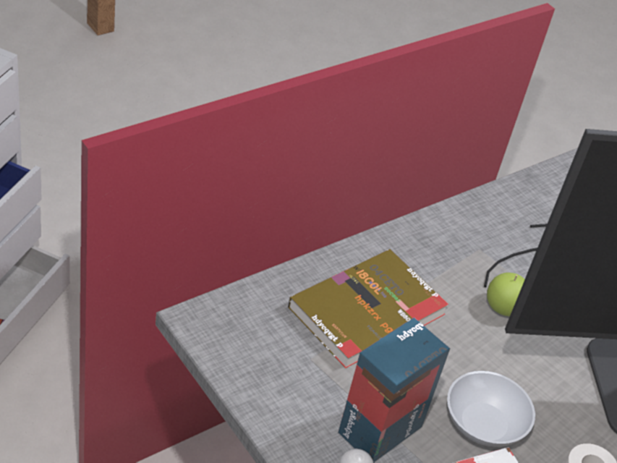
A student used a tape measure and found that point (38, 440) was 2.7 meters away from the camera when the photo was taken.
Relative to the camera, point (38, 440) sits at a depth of 2.7 meters.
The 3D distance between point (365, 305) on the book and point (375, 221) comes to 0.7 meters.
